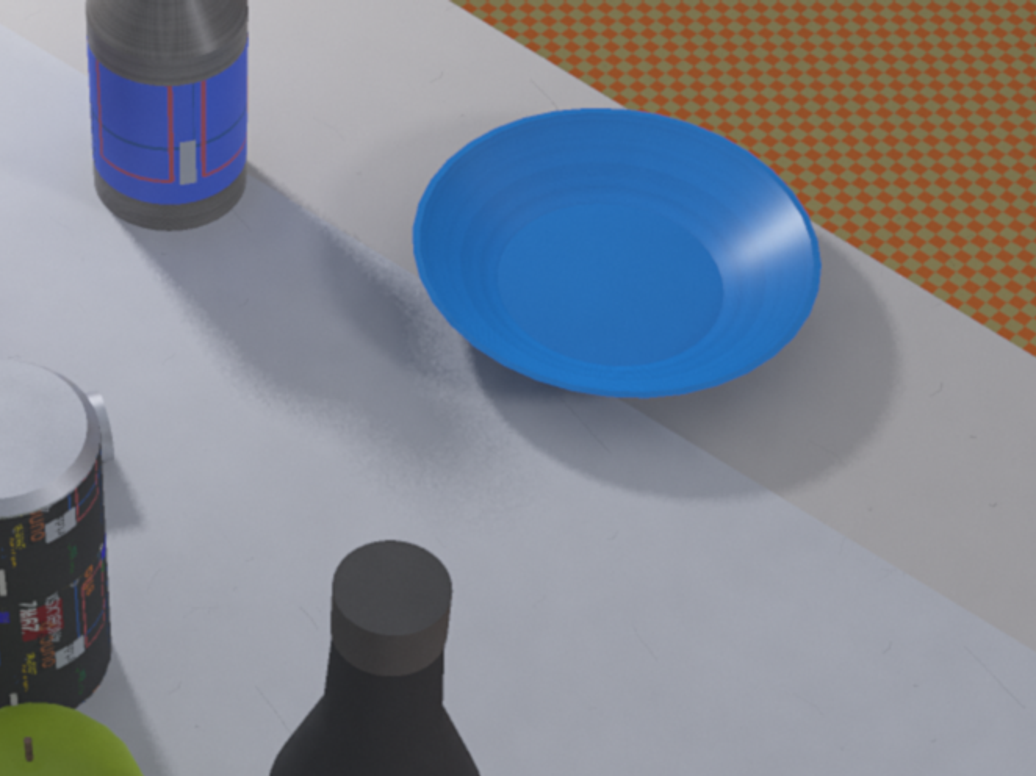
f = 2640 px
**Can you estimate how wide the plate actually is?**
around 15.8cm

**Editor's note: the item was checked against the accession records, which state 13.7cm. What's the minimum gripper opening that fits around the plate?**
13.7cm

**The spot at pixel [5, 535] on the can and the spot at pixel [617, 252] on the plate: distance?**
around 29.3cm

